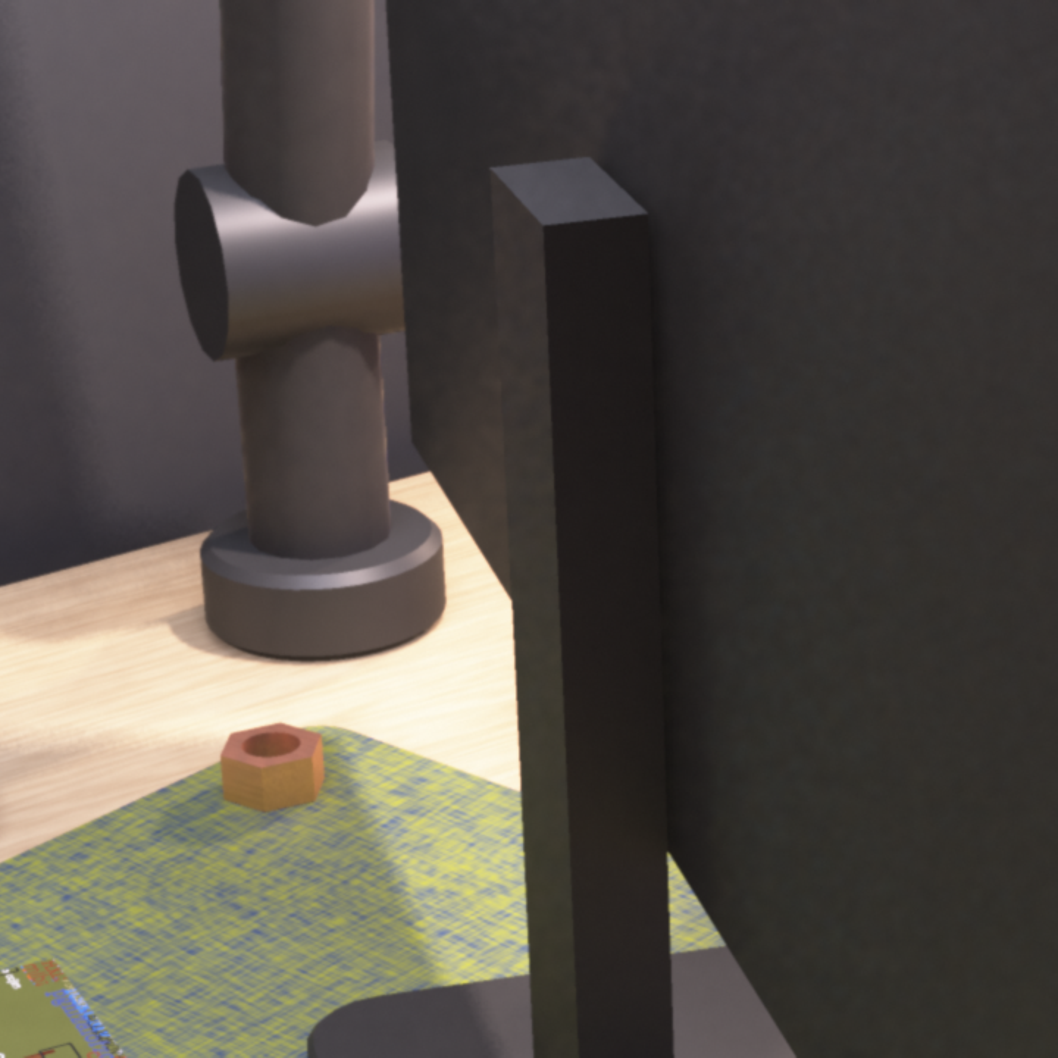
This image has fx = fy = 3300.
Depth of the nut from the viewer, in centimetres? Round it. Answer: 112
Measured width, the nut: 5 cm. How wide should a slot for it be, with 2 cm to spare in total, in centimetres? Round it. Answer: 7
